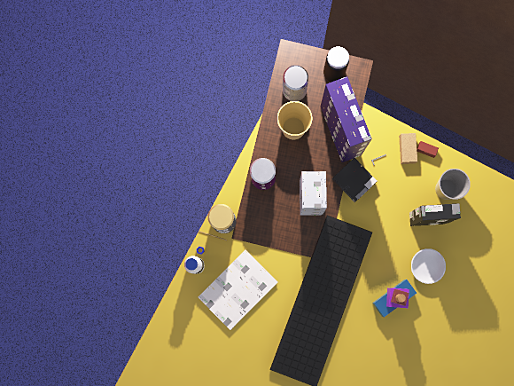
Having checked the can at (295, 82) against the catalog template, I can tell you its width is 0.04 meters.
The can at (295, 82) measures 0.04 meters across.
